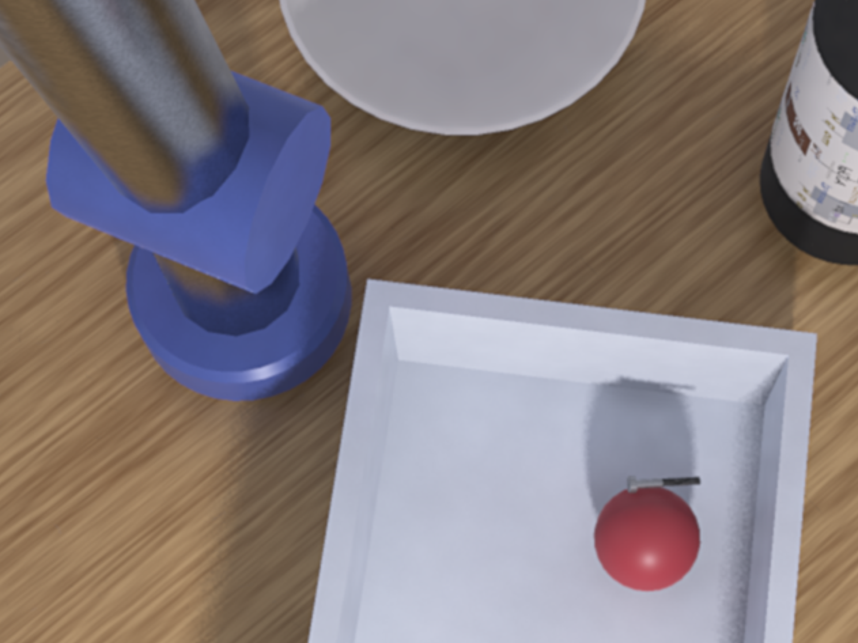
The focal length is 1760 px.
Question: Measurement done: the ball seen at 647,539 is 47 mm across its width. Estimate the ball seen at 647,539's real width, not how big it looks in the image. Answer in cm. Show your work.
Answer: Real size ≈ 4.7 cm, as given
There's nothing to calculate: the width is 4.7 cm.
